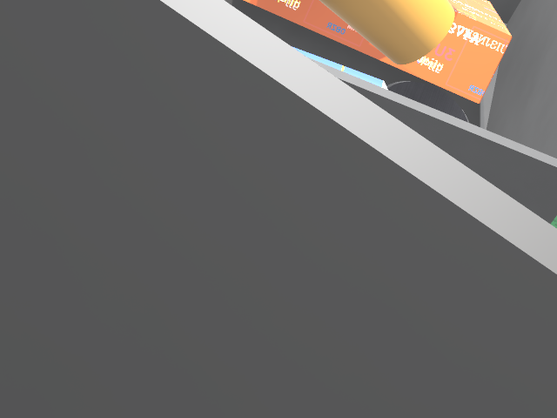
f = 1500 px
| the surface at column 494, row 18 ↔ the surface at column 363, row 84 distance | 0.302m |
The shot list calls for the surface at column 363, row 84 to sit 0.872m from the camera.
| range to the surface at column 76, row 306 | 0.707m |
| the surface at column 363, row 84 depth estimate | 0.939m |
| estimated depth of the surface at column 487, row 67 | 1.159m |
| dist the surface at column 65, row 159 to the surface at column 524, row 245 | 0.212m |
